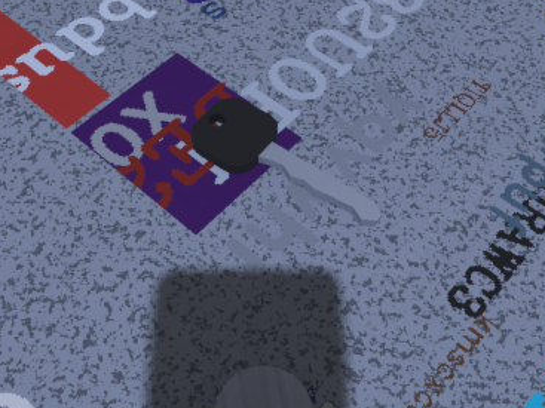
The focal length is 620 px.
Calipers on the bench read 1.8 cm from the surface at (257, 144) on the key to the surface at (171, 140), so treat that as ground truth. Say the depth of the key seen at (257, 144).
It's 12.1 cm away.
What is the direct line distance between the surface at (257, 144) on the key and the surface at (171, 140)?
I get 1.8 cm.
